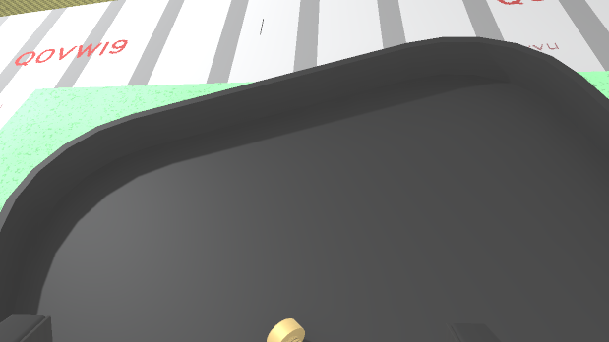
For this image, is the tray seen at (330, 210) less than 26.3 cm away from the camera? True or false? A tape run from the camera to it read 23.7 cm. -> true
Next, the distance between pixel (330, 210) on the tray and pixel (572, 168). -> roughly 11.6 cm
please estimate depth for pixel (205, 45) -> roughly 37.6 cm
